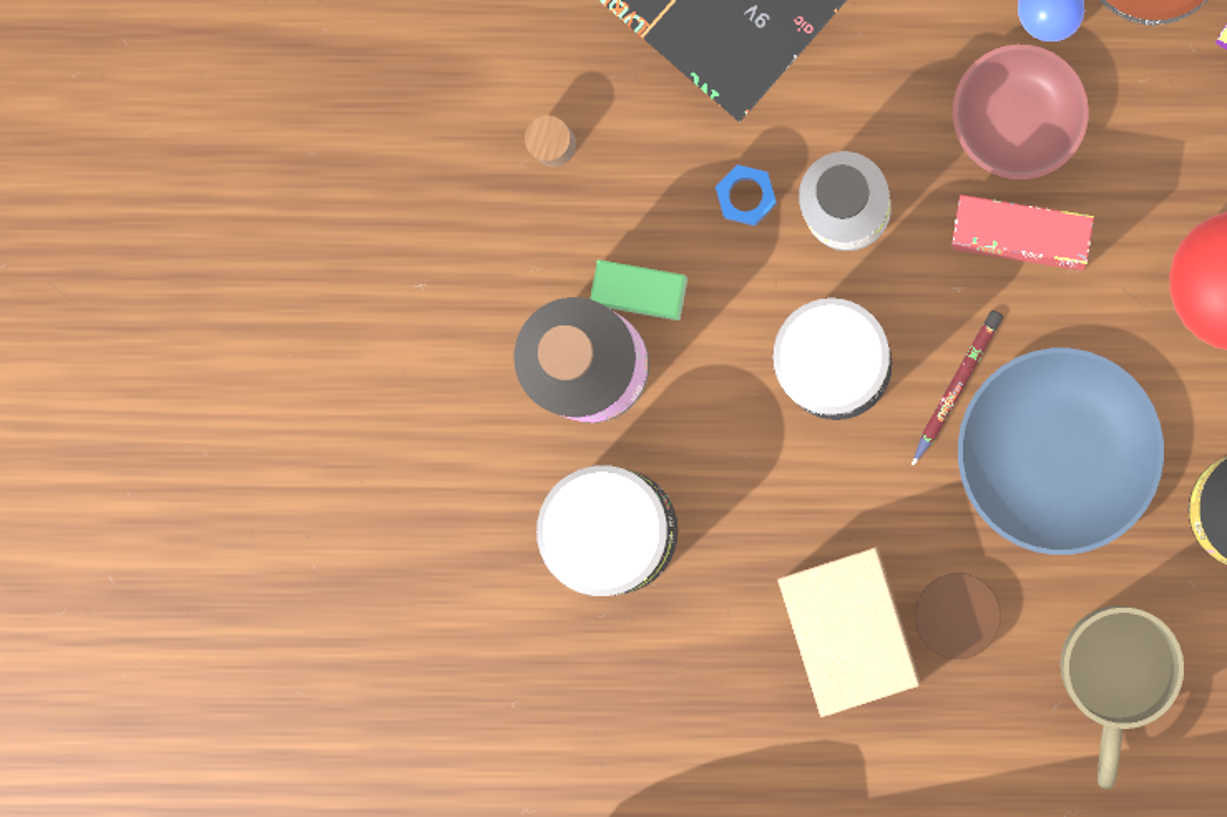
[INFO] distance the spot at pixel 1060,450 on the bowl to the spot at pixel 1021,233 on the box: 0.15 meters
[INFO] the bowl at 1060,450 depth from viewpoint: 2.66 meters
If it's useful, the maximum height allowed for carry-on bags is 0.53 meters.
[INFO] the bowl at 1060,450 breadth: 0.12 meters
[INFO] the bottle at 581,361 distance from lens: 2.48 meters
